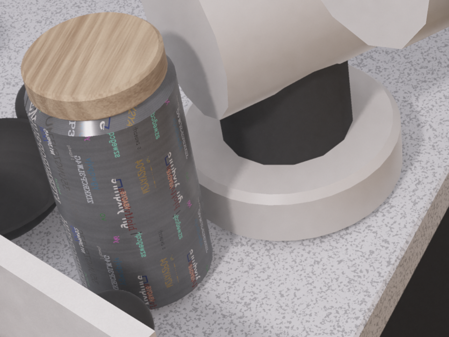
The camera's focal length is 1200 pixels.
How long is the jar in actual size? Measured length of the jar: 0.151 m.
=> 0.151 m.
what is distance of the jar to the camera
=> That's 0.539 m.
